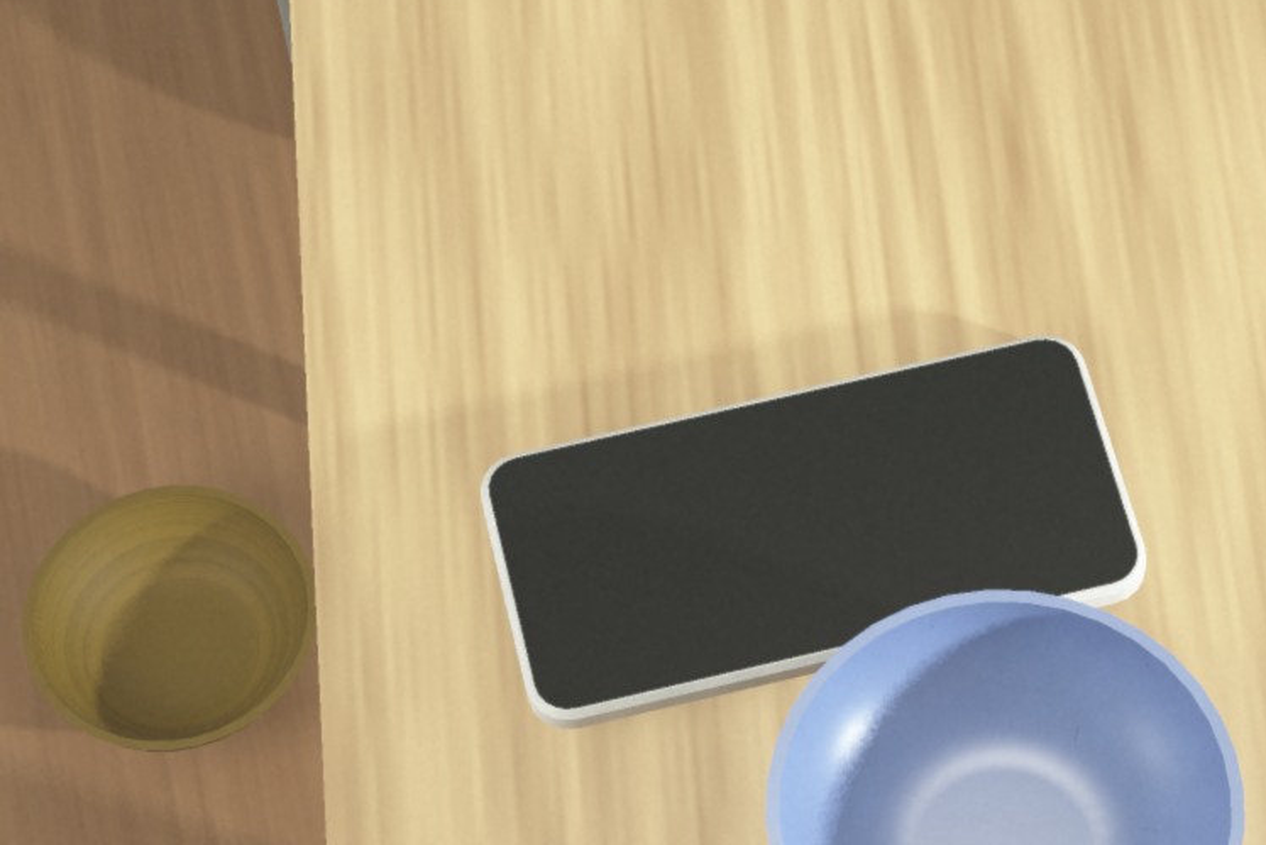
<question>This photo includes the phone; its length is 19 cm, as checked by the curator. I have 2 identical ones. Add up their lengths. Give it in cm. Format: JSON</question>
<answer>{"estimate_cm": 38}</answer>
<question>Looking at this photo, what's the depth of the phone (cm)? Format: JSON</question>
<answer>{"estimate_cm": 131.7}</answer>
